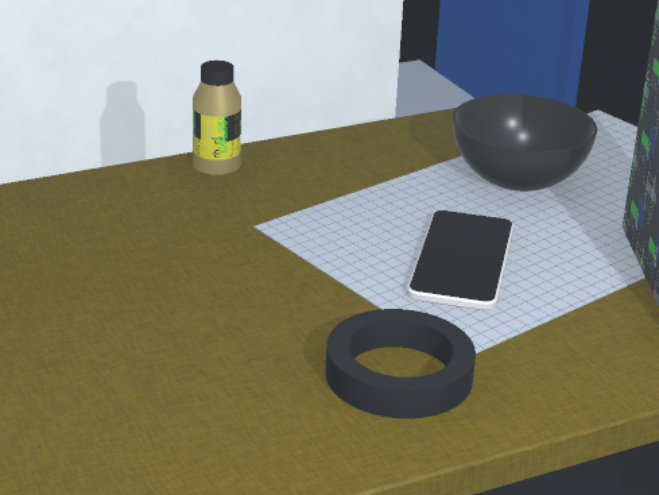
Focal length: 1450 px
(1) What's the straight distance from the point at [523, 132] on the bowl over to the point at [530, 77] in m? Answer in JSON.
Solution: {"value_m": 1.842}
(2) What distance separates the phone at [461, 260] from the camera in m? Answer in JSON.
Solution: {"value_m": 1.201}
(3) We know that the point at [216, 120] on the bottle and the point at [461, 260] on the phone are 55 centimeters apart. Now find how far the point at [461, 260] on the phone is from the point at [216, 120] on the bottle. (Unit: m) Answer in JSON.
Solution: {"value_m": 0.55}
